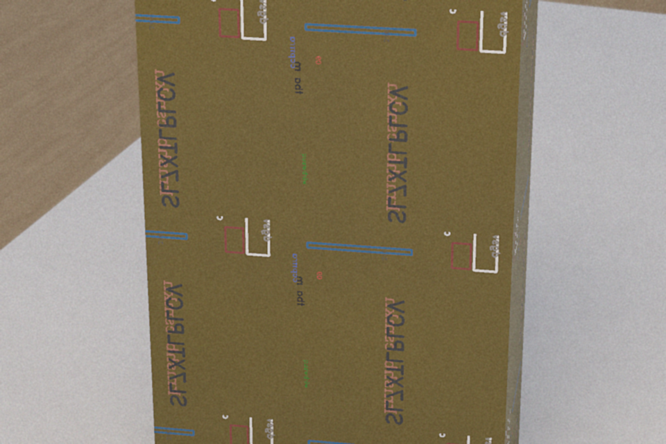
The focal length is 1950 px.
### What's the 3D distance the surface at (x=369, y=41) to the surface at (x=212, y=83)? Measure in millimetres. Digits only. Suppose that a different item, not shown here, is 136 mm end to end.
42

